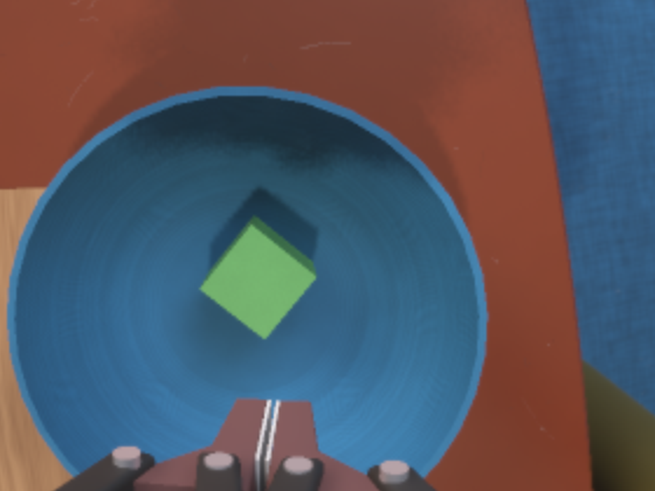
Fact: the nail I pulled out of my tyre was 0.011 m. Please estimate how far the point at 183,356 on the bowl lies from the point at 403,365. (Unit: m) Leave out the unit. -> 0.087
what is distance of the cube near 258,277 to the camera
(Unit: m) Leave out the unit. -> 0.251
